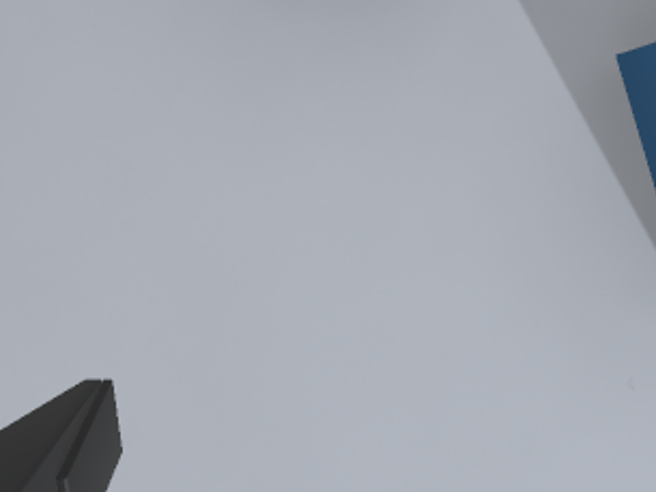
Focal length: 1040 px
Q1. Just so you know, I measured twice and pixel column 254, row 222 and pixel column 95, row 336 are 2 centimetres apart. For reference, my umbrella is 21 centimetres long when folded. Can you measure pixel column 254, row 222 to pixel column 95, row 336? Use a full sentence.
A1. Measured point to point, pixel column 254, row 222 and pixel column 95, row 336 are 2 centimetres apart.

